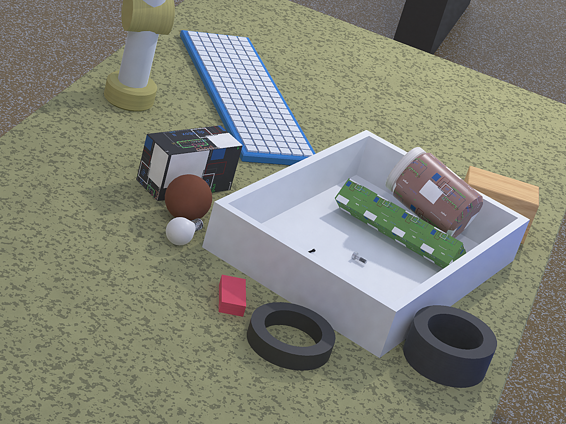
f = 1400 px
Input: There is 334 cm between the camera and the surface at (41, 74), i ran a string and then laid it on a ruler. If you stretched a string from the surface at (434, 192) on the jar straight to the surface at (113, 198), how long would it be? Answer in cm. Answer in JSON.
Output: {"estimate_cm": 40}
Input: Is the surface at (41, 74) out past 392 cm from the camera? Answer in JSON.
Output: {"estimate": false}
